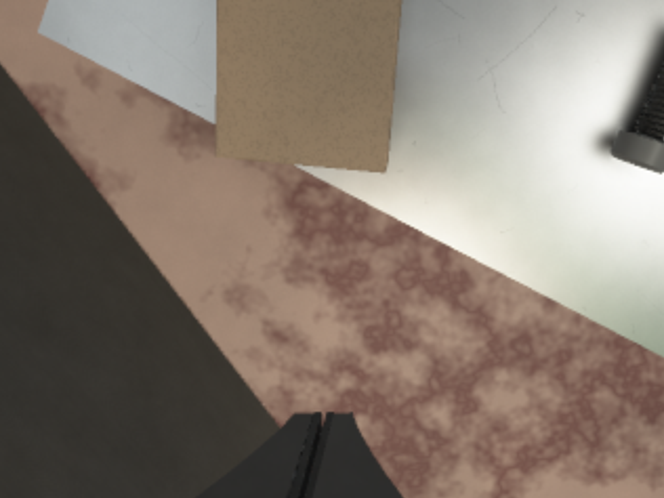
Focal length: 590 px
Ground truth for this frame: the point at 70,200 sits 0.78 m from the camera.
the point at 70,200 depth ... 0.78 m
